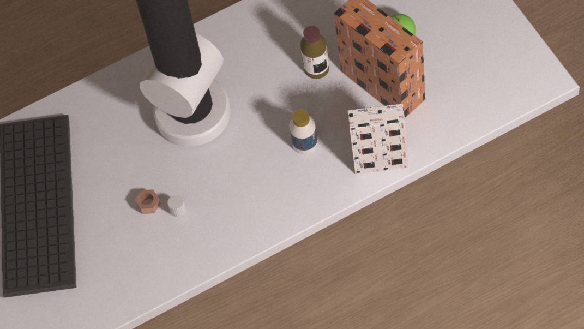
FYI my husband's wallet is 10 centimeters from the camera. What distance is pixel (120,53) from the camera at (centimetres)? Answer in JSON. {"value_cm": 406}
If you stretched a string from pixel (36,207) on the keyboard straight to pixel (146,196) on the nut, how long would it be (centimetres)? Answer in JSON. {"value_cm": 20}
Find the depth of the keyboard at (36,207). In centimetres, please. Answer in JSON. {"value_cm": 305}
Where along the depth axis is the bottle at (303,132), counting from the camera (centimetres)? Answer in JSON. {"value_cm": 301}
